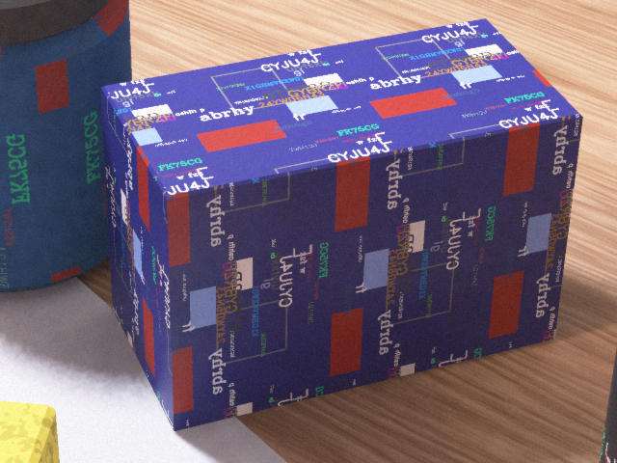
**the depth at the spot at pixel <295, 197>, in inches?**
18.9 inches

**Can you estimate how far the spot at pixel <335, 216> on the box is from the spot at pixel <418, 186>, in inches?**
1 inch

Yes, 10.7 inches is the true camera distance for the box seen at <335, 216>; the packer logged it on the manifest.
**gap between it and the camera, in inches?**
10.7 inches

